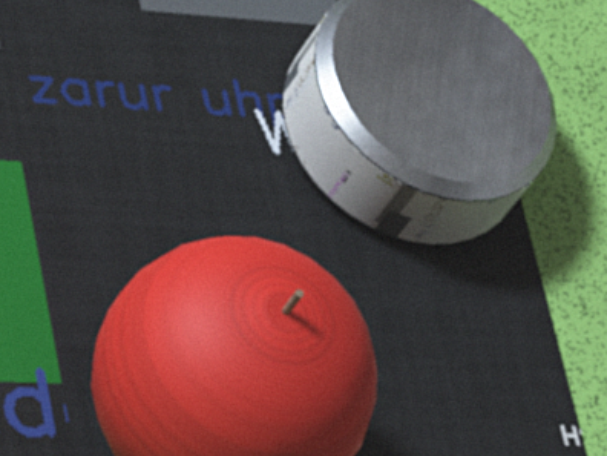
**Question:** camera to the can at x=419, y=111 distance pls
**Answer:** about 44.8 in

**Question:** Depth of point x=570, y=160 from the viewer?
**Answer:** about 47.4 in

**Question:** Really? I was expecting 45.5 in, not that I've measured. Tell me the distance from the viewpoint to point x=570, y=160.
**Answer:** about 47.4 in

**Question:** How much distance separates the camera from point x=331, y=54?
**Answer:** about 44.7 in

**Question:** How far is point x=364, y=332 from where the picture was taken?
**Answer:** about 41 in

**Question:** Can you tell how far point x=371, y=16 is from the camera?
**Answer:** about 45.4 in

